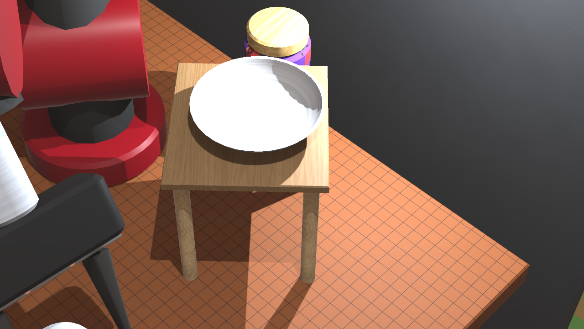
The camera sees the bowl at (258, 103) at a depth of 31 inches.
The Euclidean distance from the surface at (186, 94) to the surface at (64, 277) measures 8 inches.
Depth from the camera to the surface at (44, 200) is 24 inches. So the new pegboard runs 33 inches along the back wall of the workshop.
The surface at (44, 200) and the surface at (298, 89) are 10 inches apart.
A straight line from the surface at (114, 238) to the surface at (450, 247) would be 13 inches long.
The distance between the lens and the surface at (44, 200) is 24 inches.
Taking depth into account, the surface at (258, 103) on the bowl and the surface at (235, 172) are 3 inches apart.
